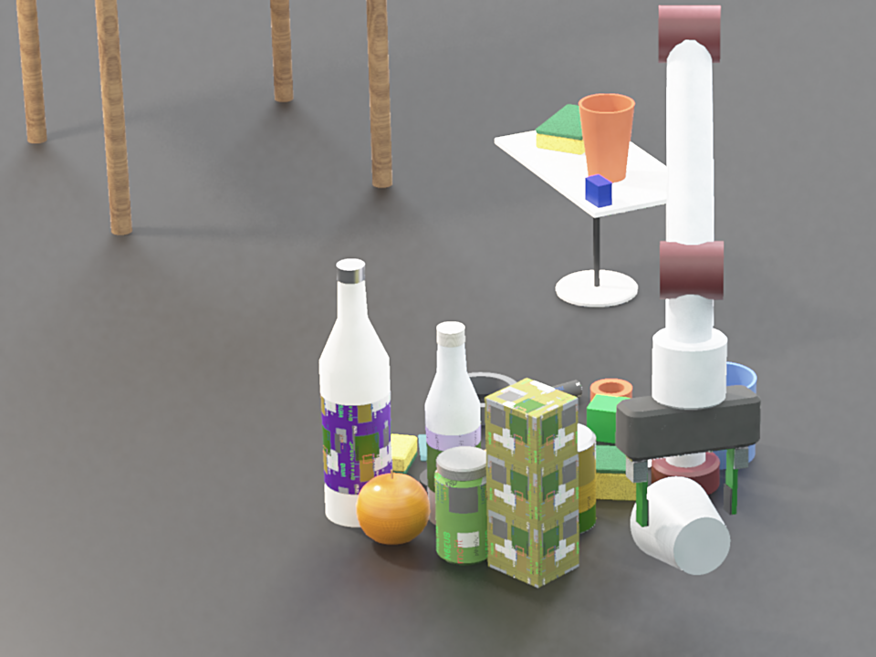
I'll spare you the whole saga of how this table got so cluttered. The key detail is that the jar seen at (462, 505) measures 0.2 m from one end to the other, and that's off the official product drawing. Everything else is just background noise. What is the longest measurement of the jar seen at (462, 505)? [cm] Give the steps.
Actual size = 20.0 cm (your figure)
No estimate is needed, so the answer is 20.0 cm.
